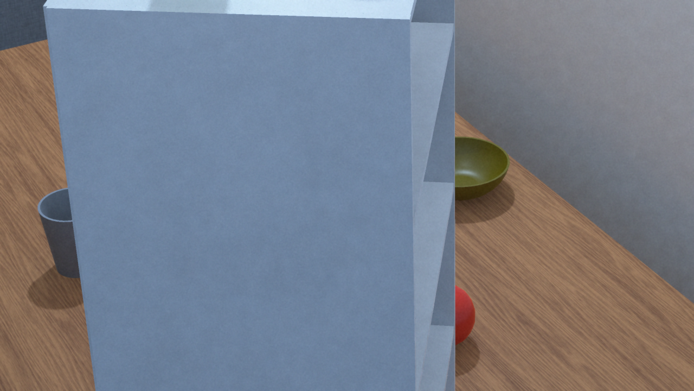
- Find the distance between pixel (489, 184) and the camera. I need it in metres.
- 2.24 m, roughly.
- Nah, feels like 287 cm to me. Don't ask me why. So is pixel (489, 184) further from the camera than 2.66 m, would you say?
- No.
